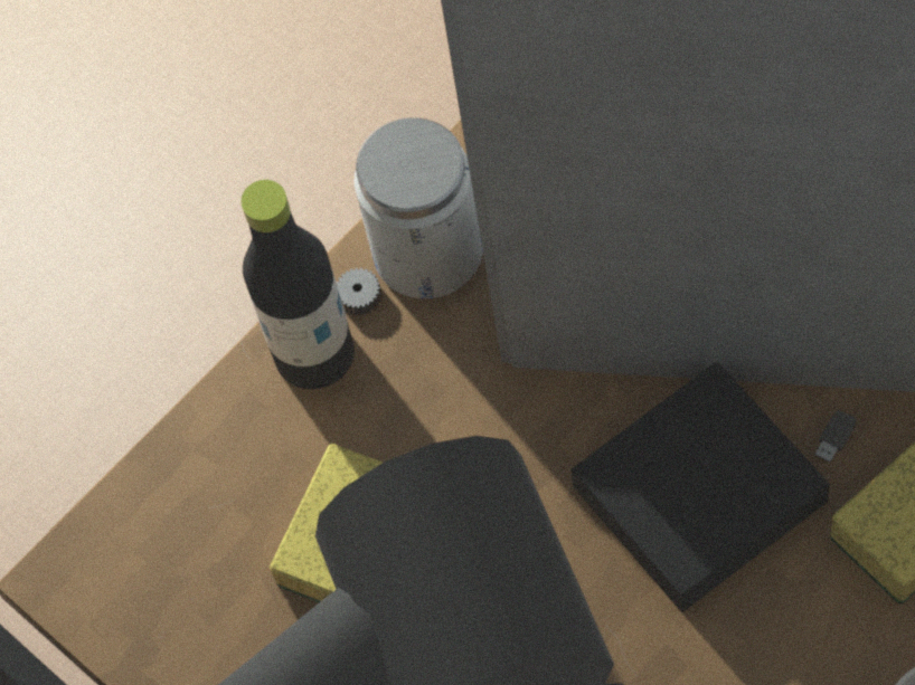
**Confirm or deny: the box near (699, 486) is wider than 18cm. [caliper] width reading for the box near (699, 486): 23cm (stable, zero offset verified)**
yes

